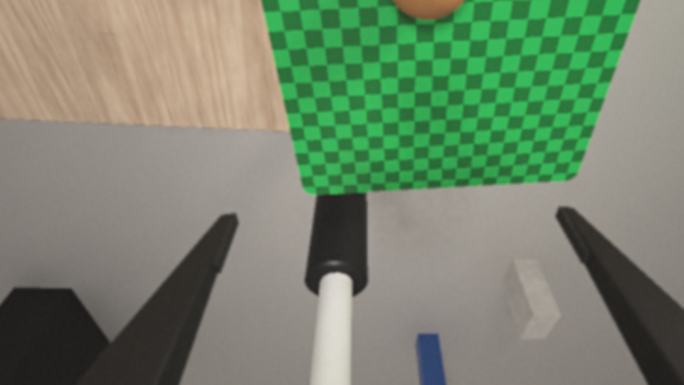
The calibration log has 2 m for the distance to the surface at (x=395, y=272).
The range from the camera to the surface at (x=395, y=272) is 2 m.
